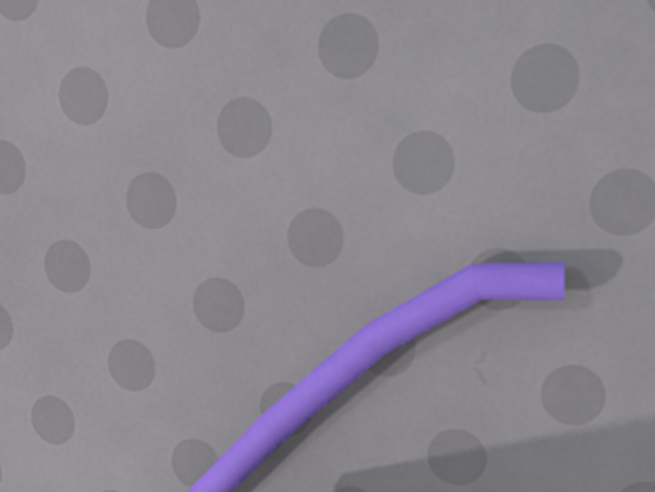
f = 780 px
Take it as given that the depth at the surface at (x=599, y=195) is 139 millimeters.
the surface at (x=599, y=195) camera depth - 139 millimeters
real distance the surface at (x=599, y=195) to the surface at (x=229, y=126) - 73 millimeters
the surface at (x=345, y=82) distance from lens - 151 millimeters
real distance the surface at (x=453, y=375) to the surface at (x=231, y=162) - 62 millimeters
